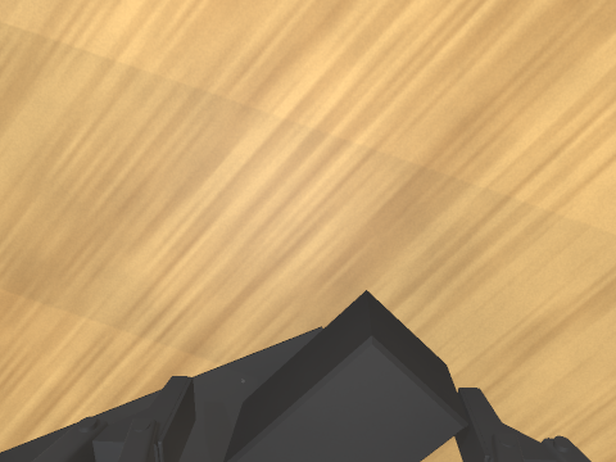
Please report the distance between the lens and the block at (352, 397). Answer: Approximately 133 millimetres
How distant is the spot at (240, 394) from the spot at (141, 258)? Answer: Approximately 62 millimetres
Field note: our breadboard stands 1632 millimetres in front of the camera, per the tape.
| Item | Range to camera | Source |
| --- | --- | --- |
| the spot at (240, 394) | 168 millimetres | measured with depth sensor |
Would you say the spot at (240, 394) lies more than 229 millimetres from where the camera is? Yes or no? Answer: No
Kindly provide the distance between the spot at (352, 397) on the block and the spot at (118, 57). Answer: Approximately 118 millimetres
